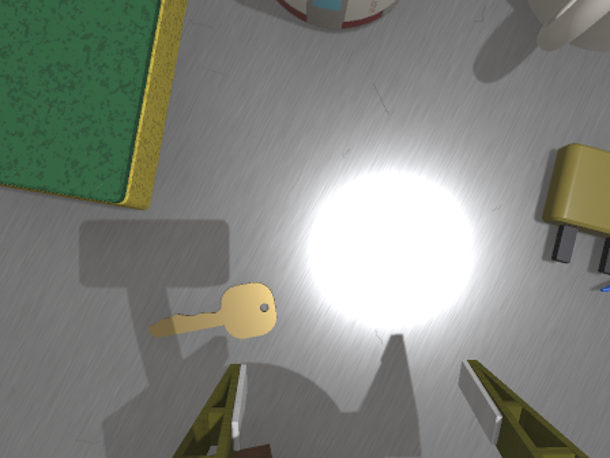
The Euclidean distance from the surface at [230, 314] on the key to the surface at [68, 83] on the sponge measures 4.4 inches.
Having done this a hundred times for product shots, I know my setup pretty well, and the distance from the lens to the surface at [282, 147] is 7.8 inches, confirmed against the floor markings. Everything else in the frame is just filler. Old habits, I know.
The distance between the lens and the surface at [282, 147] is 7.8 inches.
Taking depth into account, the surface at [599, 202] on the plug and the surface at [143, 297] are 8.1 inches apart.
